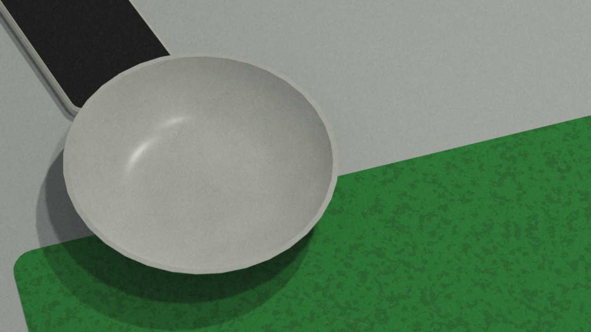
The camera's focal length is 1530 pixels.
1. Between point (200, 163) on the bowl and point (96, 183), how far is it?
Roughly 6.1 cm
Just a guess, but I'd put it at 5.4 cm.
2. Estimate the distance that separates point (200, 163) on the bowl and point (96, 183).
Roughly 6.1 cm
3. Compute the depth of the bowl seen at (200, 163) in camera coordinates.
Roughly 85.8 cm
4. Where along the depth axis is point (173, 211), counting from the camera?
Roughly 83.8 cm
